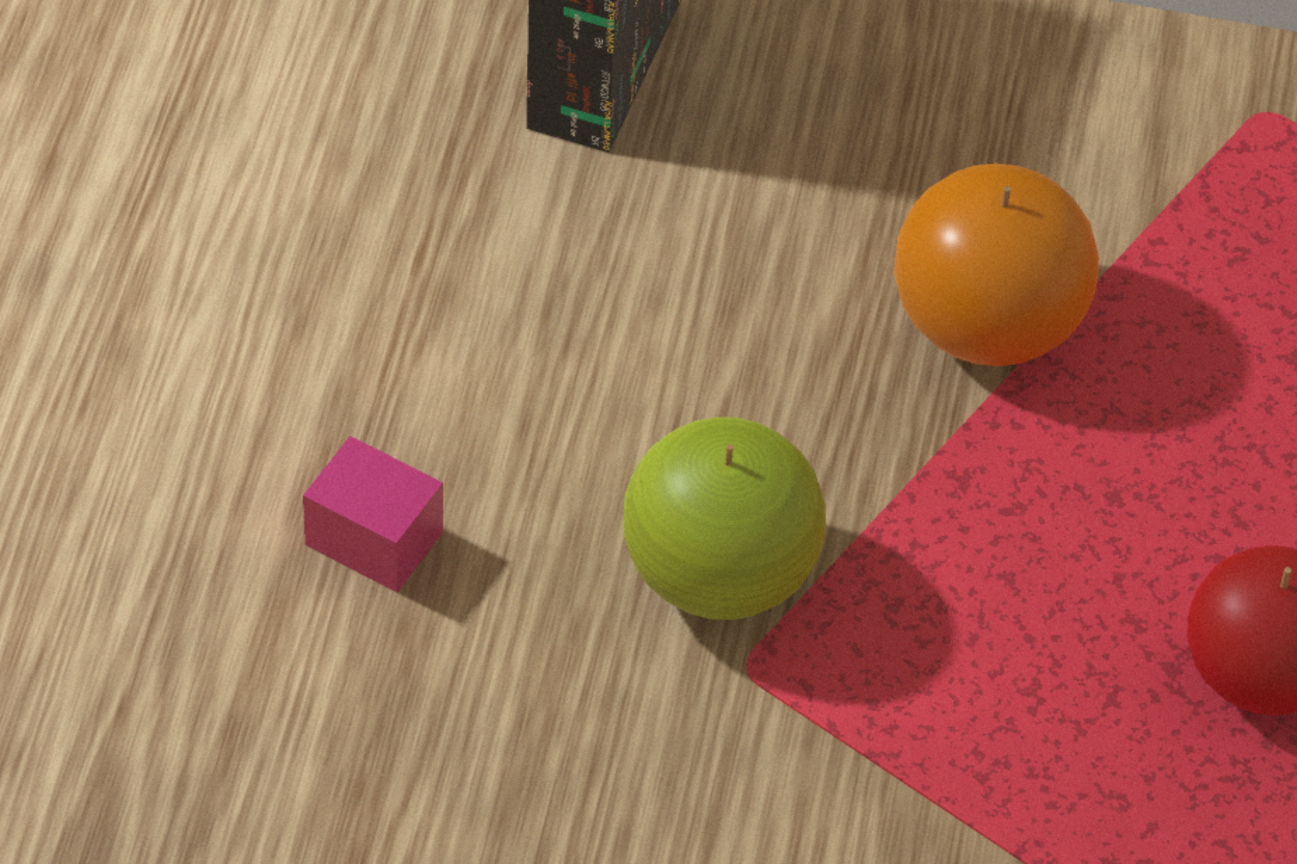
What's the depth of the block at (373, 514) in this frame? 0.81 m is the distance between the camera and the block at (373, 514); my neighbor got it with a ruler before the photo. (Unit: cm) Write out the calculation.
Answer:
Distance from the camera ≈ 81.0 cm (from the question)
There's nothing to calculate: the depth is 81.0 cm.
